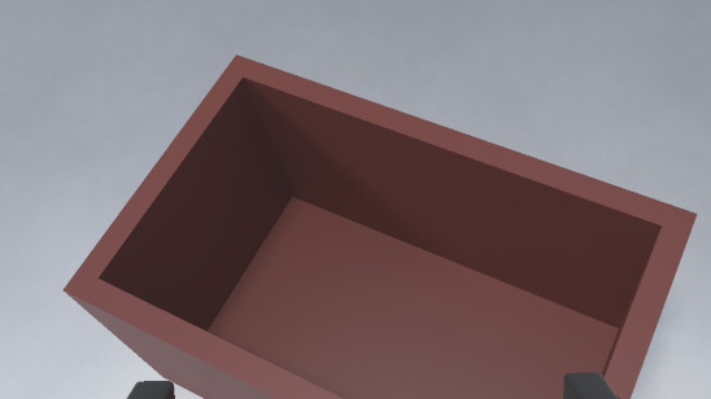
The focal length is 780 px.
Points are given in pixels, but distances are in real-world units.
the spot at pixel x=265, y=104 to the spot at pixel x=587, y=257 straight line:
10.2 centimetres
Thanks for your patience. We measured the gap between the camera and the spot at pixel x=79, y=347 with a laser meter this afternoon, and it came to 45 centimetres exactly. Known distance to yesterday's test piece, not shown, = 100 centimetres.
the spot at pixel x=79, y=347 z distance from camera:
45 centimetres
